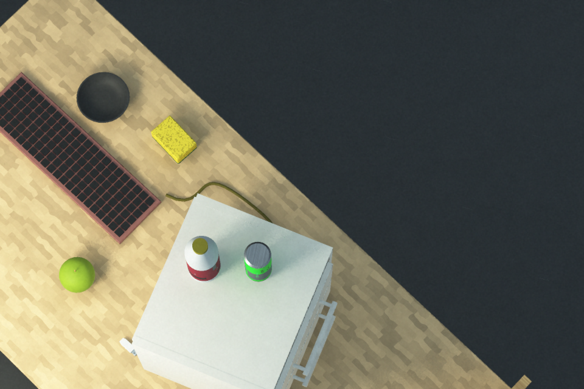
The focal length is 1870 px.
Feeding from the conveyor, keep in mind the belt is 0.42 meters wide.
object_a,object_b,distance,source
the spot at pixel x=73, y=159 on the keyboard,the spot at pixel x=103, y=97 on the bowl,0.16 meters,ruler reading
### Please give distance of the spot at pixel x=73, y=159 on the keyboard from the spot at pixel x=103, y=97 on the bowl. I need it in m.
0.16 meters

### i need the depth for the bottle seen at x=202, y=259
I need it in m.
about 3.63 meters

